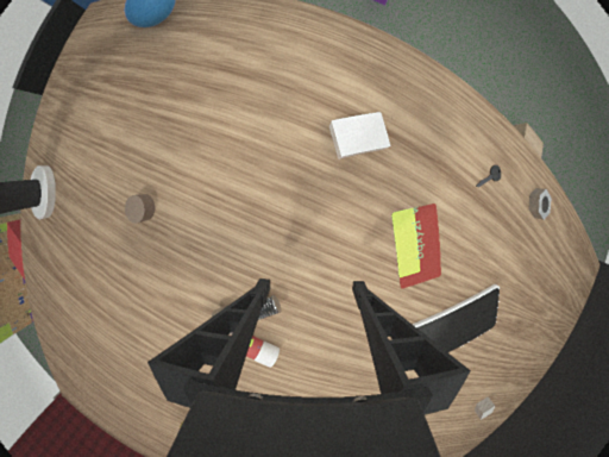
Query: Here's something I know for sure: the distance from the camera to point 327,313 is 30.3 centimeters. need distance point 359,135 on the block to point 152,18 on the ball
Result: 35.7 centimeters
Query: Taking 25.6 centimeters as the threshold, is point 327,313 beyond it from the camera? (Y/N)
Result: Y
